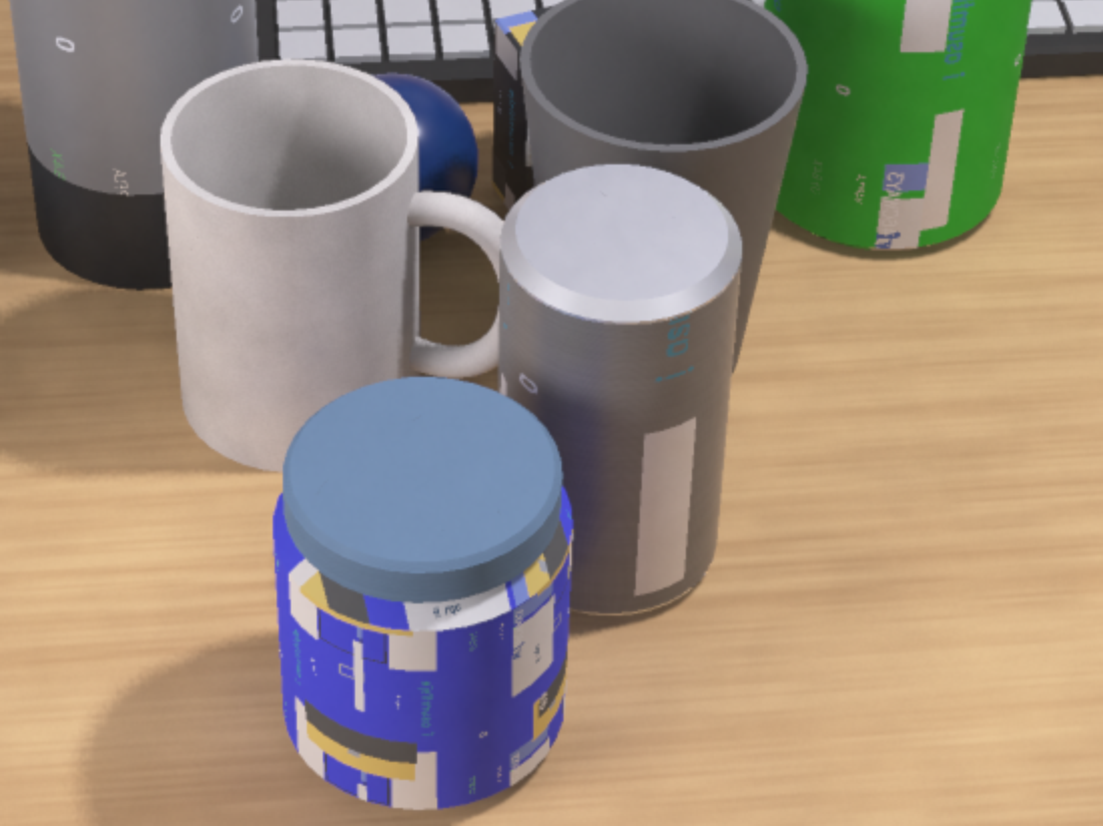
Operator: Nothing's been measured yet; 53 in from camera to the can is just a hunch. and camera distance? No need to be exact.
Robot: 31 in
